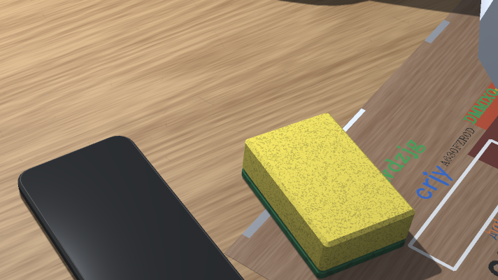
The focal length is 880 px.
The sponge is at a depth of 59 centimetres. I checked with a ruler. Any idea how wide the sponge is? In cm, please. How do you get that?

Distance from the camera = 59.0 cm (given)
Edges: (279, 226), (369, 159)
Apparent size = √((369 - 279)² + (226 - 159)²) = 112 px
Actual size = distance from the camera · apparent size / focal length = 59.0 · 112 / 880 = 7.5 cm
